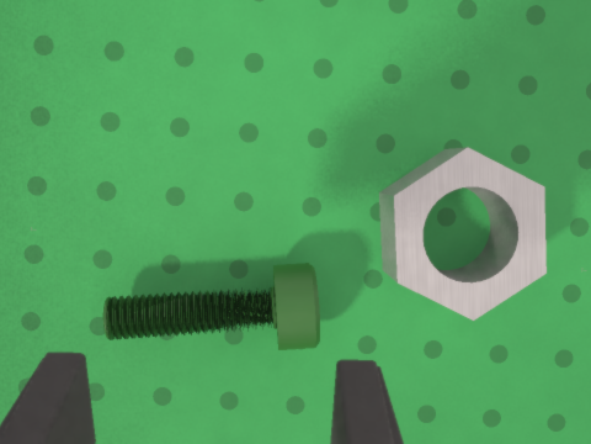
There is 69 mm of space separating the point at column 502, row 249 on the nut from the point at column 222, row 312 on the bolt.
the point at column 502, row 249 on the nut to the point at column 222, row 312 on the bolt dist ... 69 mm
